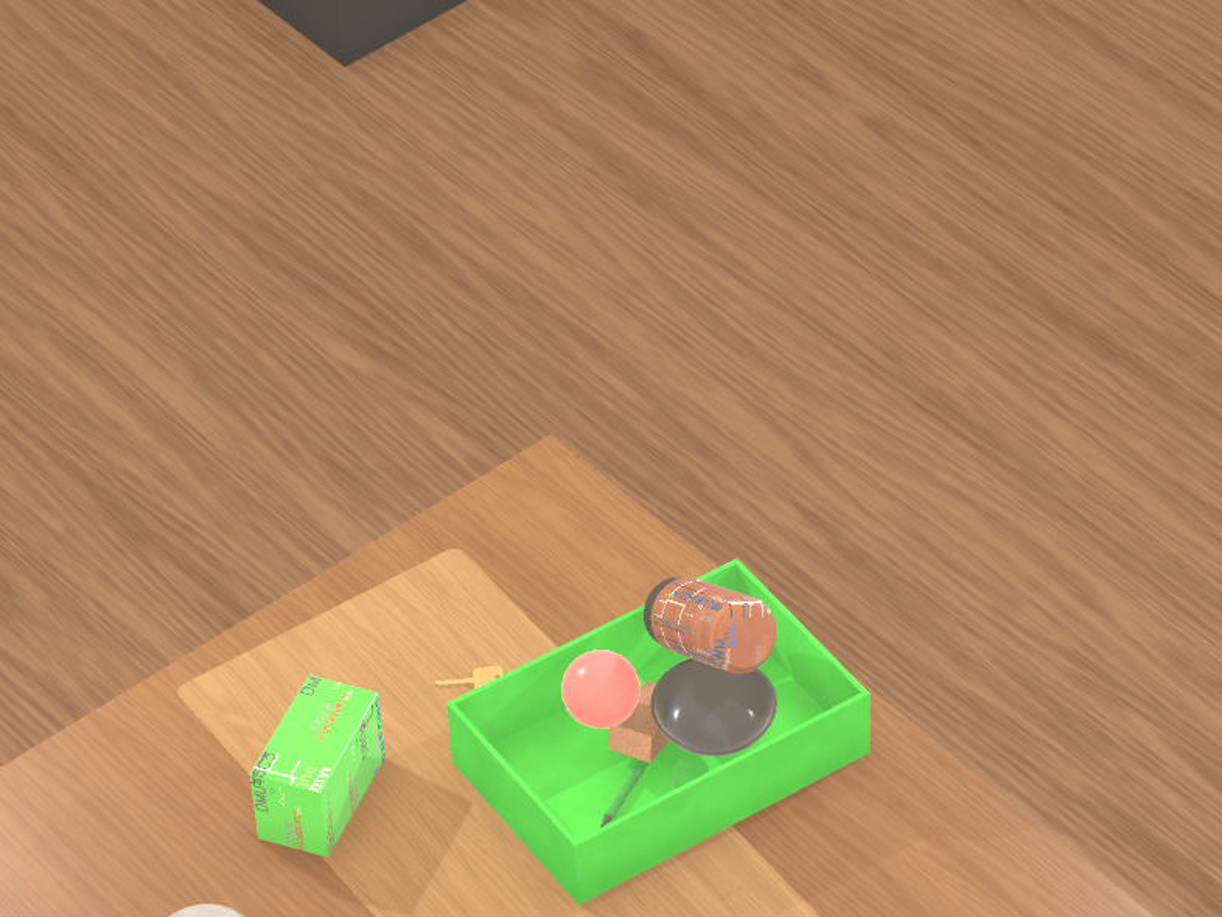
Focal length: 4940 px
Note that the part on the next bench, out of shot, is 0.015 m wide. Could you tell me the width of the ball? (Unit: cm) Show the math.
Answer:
Depth: about 420.1 cm
Endpoints: (573, 716), (627, 662)
Size in pixels = sqrt((627 - 573)^2 + (716 - 662)^2) = 76 px
Real size = depth * size in pixels / focal length = 420.1 * 76 / 4940 = 6.5 cm
